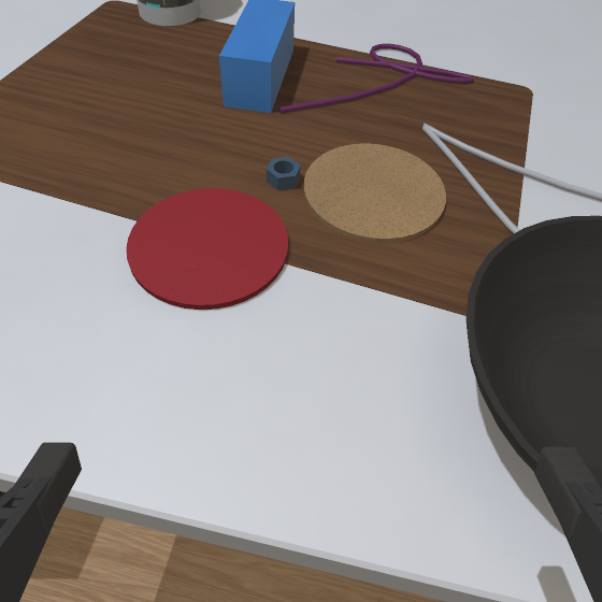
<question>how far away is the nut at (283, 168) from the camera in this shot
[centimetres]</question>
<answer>33 centimeters</answer>
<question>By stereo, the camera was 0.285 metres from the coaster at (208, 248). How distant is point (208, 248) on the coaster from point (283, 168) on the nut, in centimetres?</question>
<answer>8.3 centimeters</answer>
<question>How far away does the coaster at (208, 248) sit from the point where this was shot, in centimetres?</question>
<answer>28.5 centimeters</answer>
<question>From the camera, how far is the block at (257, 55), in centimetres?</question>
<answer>34.8 centimeters</answer>
